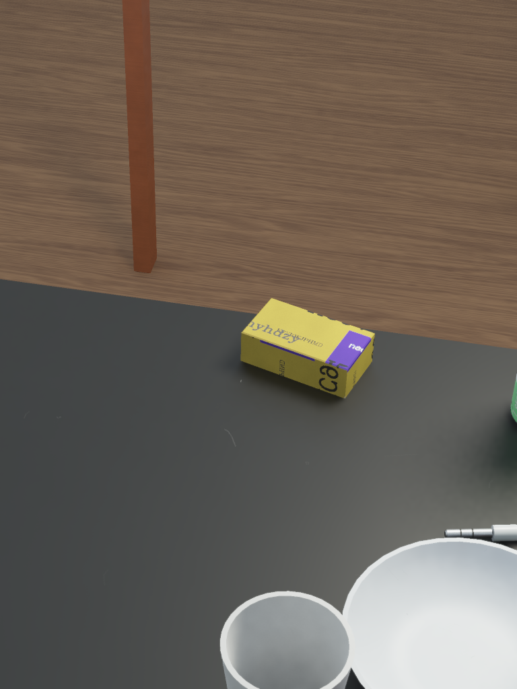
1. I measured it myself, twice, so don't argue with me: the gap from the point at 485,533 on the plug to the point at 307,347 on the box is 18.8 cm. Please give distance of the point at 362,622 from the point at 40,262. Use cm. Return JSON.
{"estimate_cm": 192.2}
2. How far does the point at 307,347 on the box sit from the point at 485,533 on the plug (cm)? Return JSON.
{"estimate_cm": 18.8}
